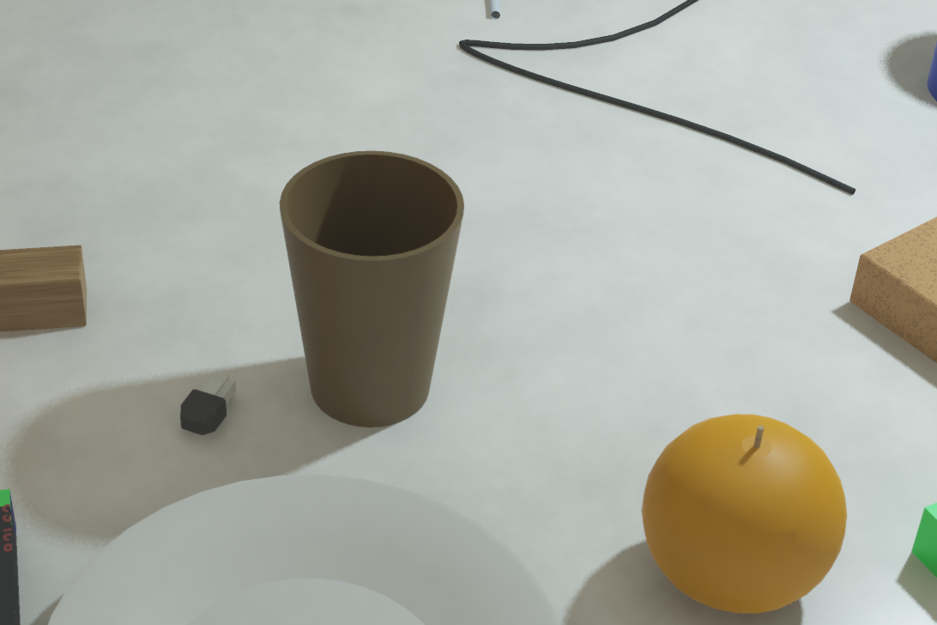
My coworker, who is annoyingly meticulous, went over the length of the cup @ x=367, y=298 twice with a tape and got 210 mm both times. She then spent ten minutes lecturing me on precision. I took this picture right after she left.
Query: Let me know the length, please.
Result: 210 mm.
